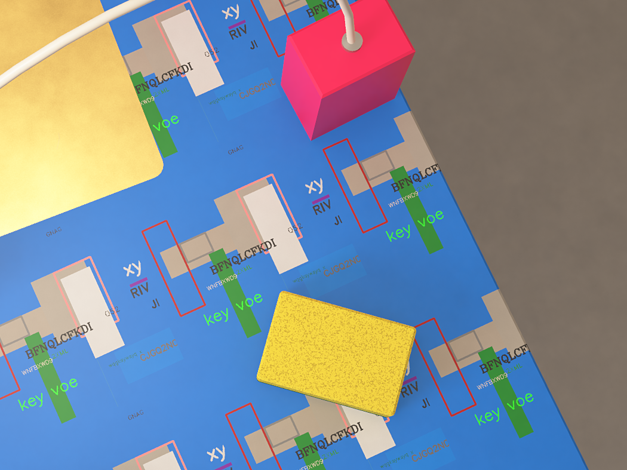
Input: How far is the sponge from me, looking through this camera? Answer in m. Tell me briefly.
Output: Estimated at 1.15 meters.
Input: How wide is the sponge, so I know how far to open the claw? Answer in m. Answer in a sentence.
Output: My estimate is 0.074 meters.
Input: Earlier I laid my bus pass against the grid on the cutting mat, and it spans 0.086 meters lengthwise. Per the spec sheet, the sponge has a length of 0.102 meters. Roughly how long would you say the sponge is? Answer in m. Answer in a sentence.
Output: It's 0.102 meters long.
